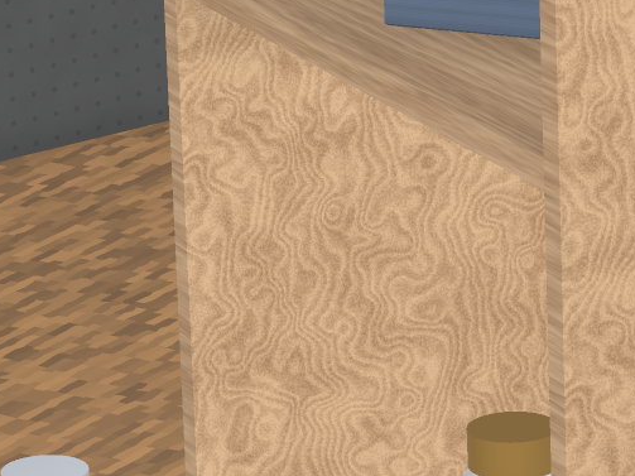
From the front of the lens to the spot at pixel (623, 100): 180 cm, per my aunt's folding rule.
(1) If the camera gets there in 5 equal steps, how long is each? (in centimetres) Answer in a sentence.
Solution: Going by the figure you gave, it's 36 cm.
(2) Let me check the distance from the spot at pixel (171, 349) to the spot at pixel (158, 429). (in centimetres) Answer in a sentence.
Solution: Between the spot at pixel (171, 349) and the spot at pixel (158, 429), the distance is 24 cm.
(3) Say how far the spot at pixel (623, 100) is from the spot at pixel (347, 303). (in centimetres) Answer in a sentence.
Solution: The direct distance between the spot at pixel (623, 100) and the spot at pixel (347, 303) works out to 35 cm.
